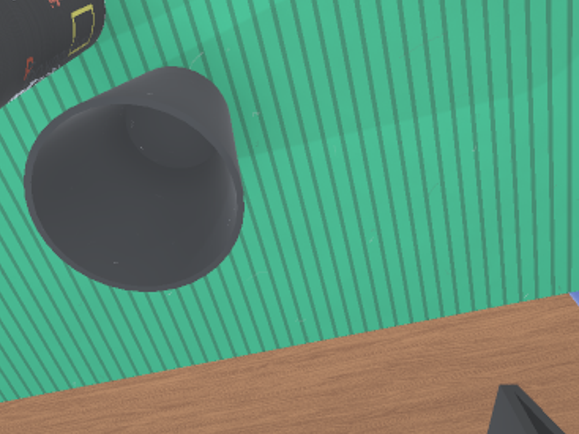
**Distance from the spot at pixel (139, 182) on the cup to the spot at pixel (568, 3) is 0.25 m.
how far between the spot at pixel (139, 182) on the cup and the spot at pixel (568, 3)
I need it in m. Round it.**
0.25

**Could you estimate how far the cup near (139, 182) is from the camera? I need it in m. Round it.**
0.3

